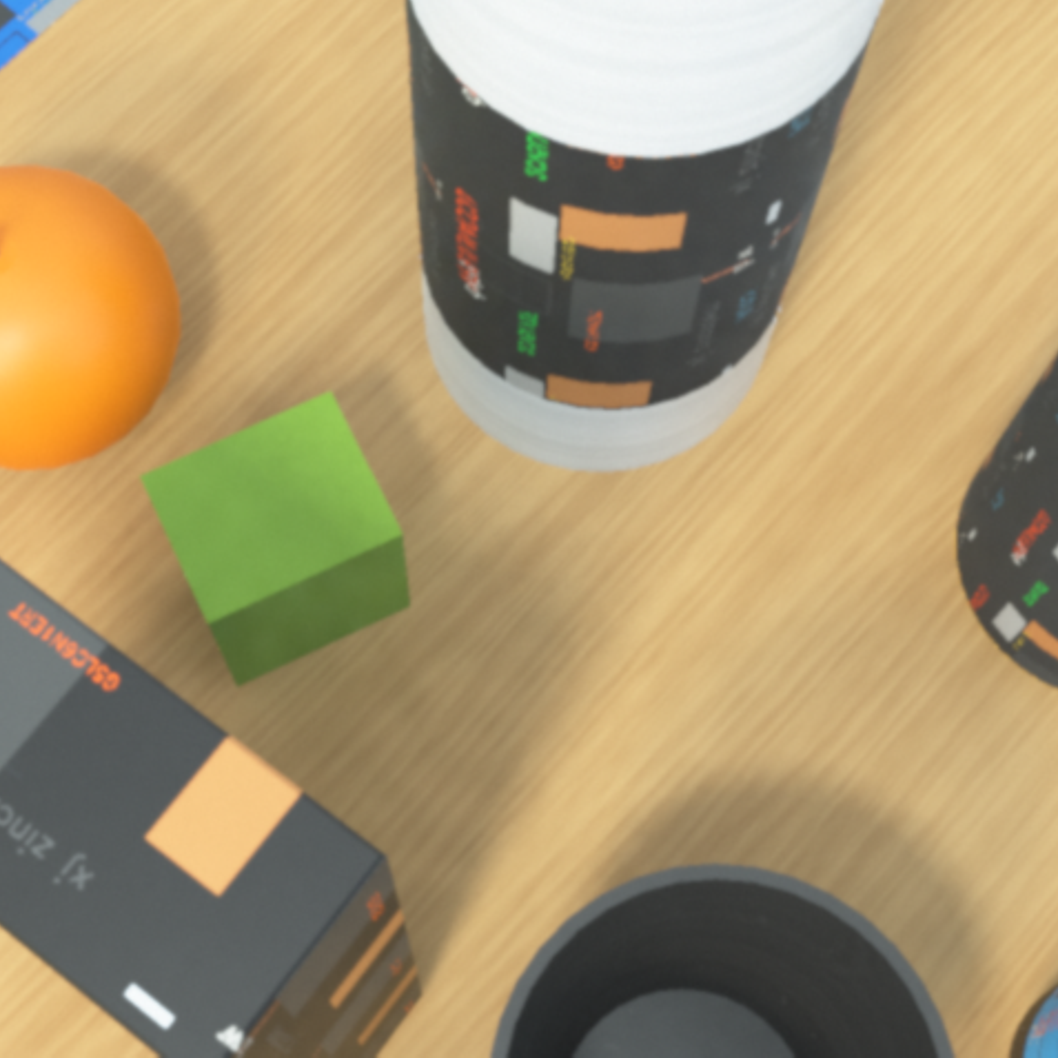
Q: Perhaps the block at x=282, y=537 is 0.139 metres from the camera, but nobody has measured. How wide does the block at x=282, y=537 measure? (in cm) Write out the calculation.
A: Depth ≈ 42.7 cm
Edges: (190, 580), (381, 492)
Apparent span = √((381 - 190)² + (580 - 492)²) = 210 px
Focal length ≈ 1980 px
Actual span = depth × apparent span / focal length = 42.7 × 210 / 1980 = 4.5 cm
